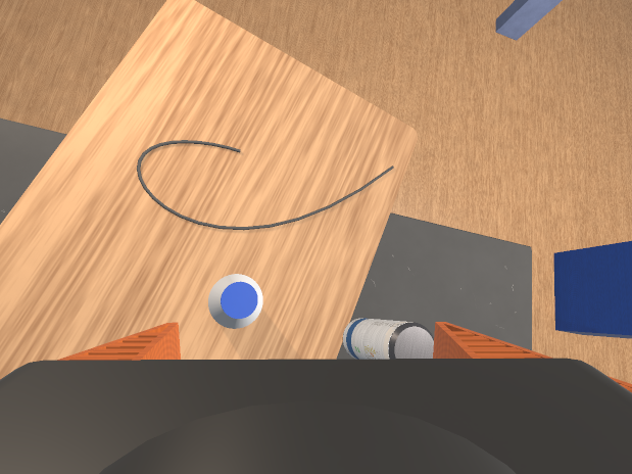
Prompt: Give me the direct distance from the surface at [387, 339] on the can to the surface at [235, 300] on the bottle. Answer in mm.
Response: About 157 mm.

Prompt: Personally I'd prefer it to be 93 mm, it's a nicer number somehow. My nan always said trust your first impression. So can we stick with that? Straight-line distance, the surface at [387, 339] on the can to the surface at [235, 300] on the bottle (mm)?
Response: About 157 mm.

